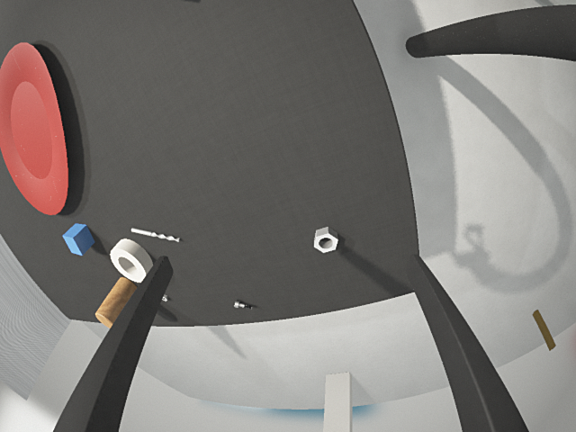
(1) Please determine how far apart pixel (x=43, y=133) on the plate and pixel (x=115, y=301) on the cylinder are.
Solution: Roughly 25.1 cm
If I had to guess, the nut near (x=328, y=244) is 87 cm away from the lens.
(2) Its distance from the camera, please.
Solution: Roughly 21.5 cm
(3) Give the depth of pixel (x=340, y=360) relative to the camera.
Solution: Roughly 197.3 cm
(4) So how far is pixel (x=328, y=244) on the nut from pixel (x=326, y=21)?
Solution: Roughly 18.1 cm
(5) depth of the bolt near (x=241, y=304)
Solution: Roughly 28 cm
